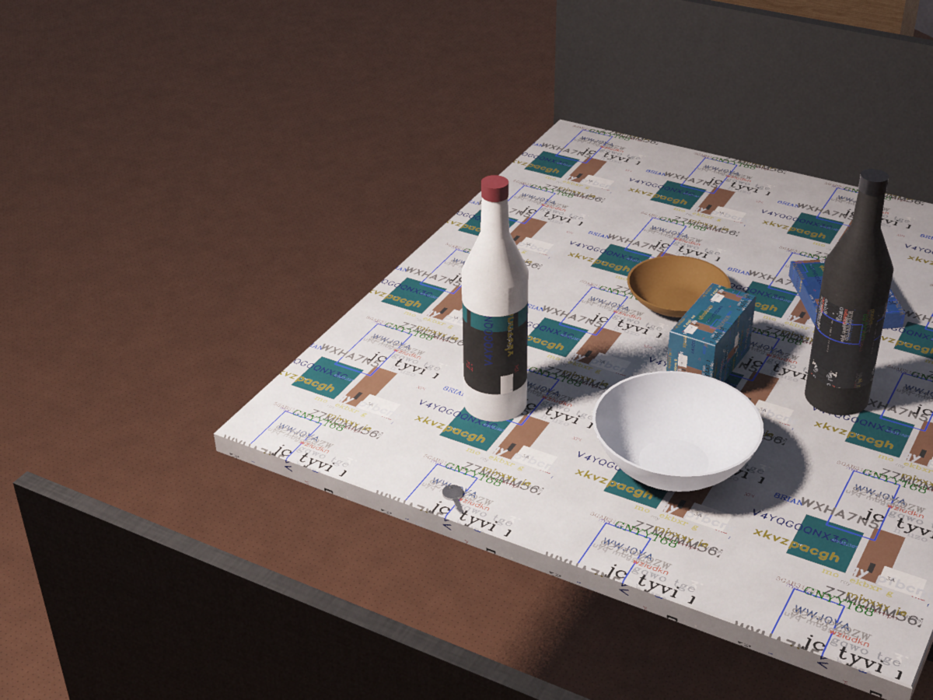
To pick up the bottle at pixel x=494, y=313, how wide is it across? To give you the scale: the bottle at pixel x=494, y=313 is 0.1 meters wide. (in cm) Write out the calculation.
Physical span ≈ 10.0 cm (your figure)
No estimate is needed, so the answer is 10.0 cm.
